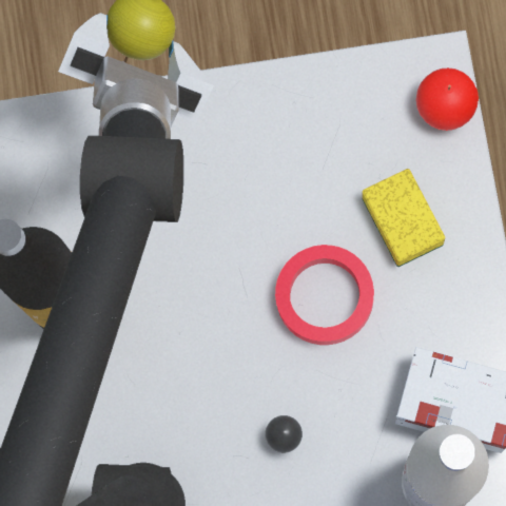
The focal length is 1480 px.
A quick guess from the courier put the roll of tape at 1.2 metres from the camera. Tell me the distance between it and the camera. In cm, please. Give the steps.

Real size ≈ 10.6 cm
Edge pixels: (275, 294), (373, 294)
Apparent size = 373 - 275 = 98 px
Distance from the camera = focal length · real size / apparent size = 1480 · 10.6 / 98 = 160.1 cm
